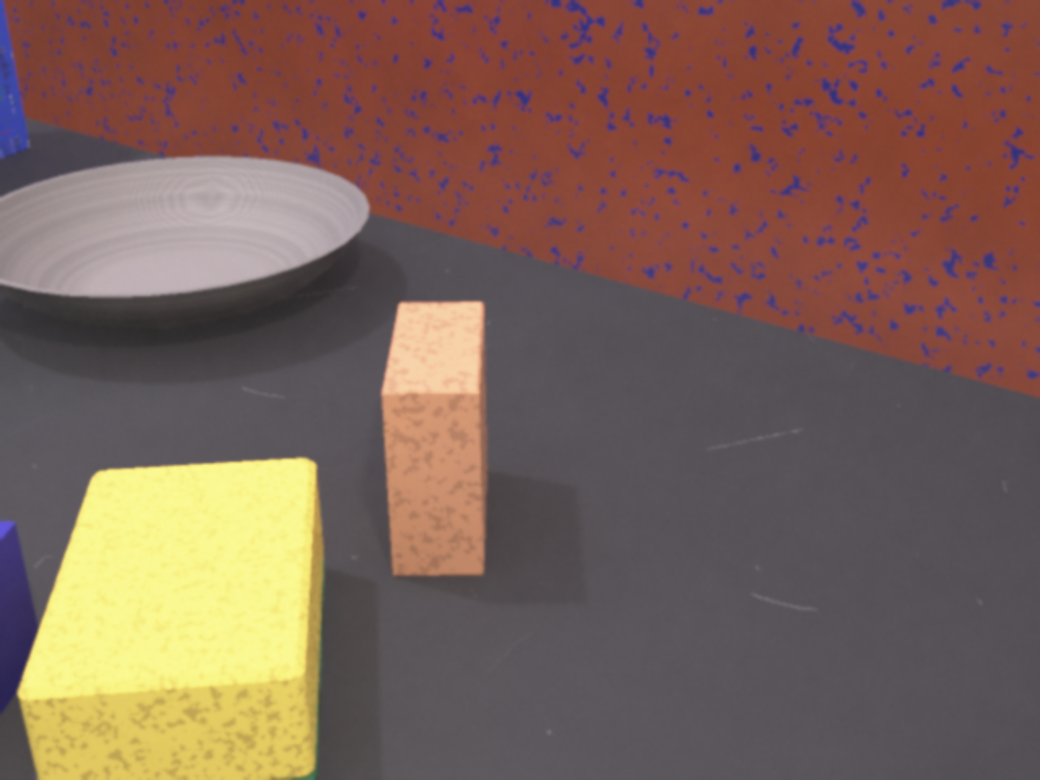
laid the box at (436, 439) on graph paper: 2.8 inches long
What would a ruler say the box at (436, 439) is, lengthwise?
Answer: 2.8 inches
